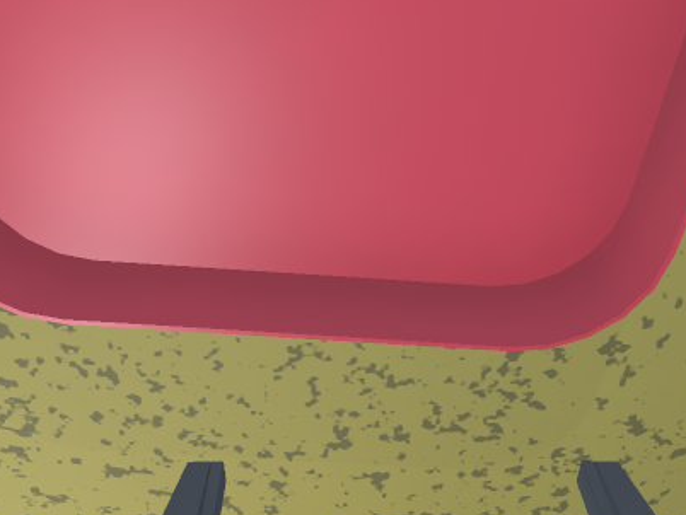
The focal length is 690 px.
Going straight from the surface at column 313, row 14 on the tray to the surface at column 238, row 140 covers 2.2 in.
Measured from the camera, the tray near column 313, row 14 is 9.3 in away.
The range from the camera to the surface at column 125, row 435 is 14.2 in.
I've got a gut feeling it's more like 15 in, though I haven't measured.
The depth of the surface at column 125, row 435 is 14.2 in.
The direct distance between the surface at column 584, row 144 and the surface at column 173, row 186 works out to 6.4 in.
